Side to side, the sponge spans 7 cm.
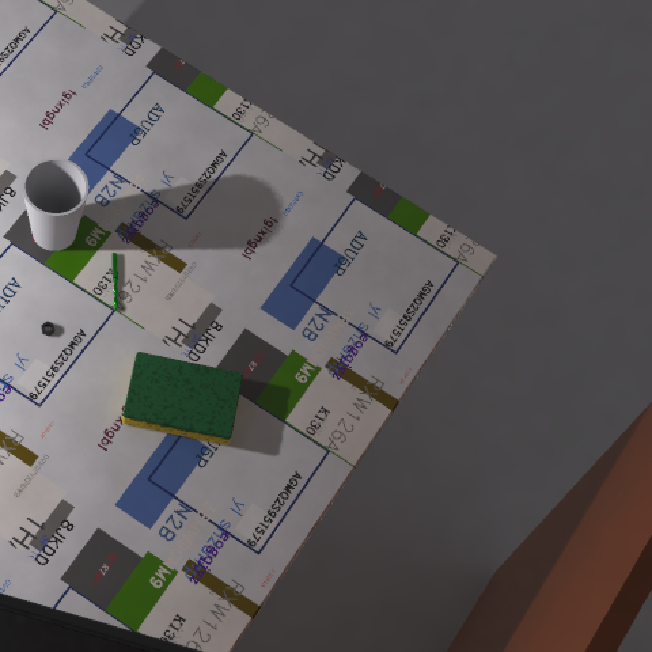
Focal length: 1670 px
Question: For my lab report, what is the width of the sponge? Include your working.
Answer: Real size ≈ 7.0 cm, as given
So the width is 7.0 cm.
